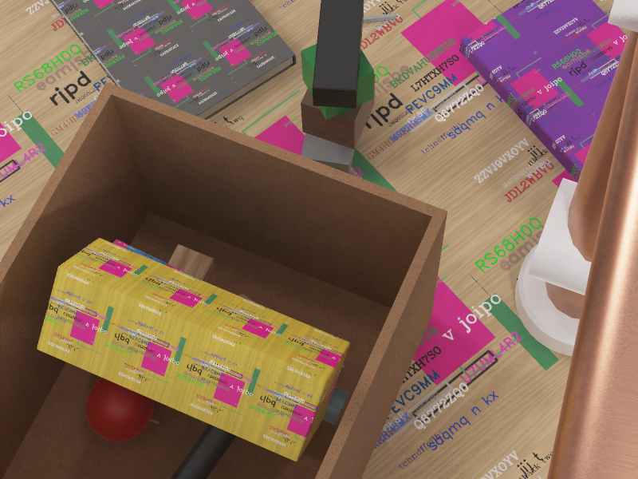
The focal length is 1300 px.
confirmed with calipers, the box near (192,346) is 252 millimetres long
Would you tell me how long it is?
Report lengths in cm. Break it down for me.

Actual span ≈ 25.2 cm, as given
There's nothing to calculate: the length is 25.2 cm.
